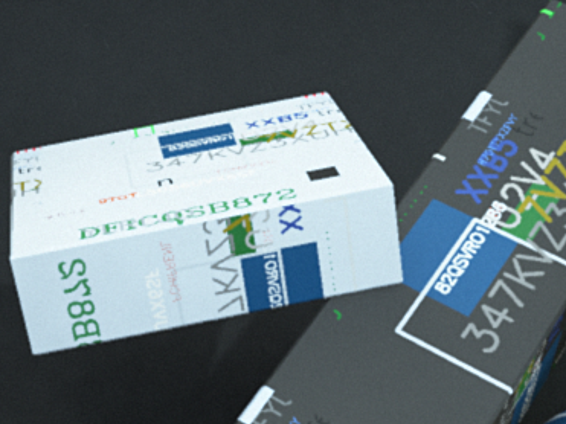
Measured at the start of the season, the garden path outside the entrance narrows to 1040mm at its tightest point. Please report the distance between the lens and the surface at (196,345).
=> It's about 371mm away.
